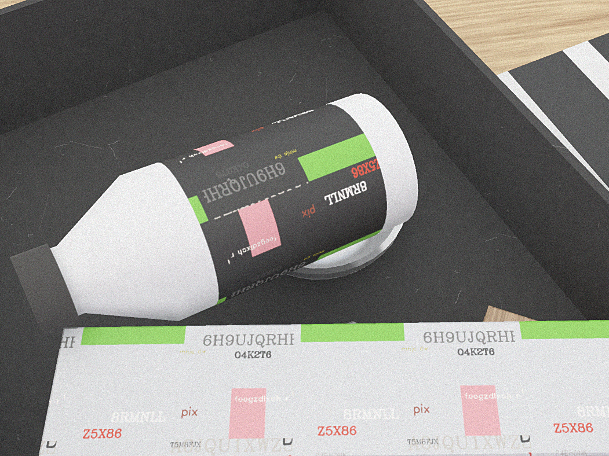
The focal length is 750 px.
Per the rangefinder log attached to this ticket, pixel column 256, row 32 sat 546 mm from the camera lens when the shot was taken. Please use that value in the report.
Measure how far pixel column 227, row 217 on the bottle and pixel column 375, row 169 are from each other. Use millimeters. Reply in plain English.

The segment joining pixel column 227, row 217 on the bottle and pixel column 375, row 169 has a length of 73 mm.

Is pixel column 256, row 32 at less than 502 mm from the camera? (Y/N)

N

